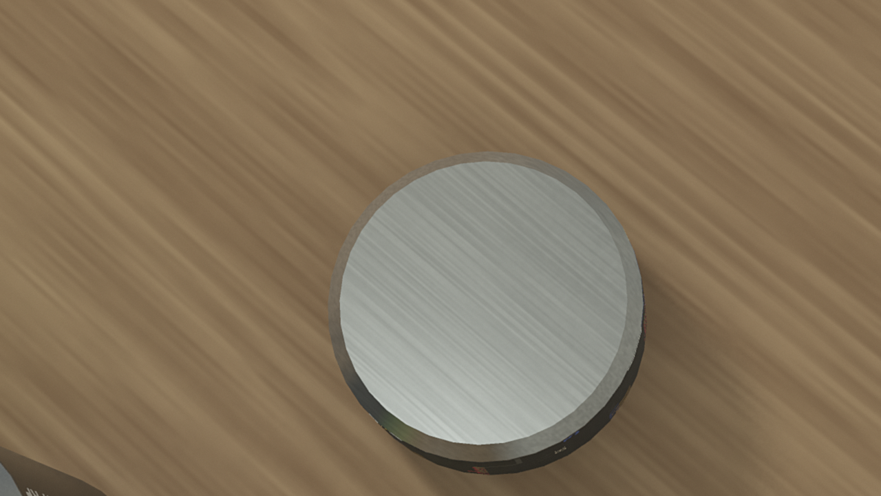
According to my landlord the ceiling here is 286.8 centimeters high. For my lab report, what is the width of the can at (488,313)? 8.7 centimeters.
